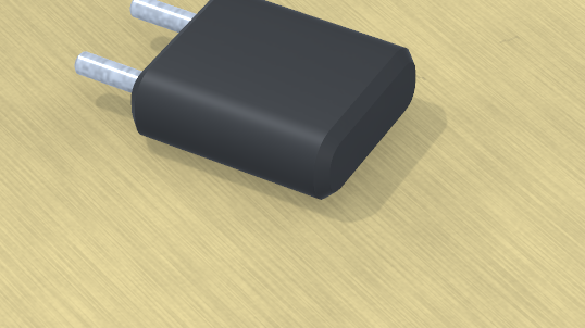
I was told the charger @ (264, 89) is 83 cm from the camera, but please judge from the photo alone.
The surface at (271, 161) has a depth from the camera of 55.5 cm.
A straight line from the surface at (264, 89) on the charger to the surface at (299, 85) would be 0.6 cm long.
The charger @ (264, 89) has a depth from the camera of 56 cm.
